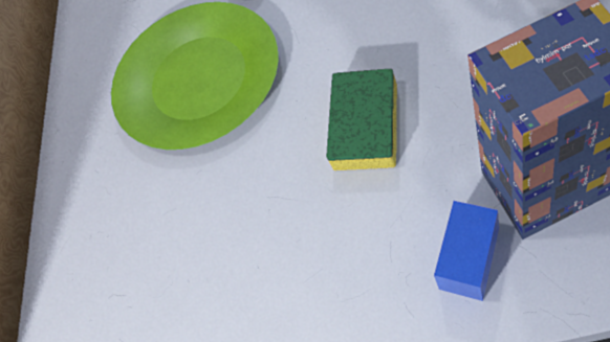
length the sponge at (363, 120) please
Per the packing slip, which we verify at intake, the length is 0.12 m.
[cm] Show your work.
Actual size = 12.0 cm (your figure)
So the length is 12.0 cm.
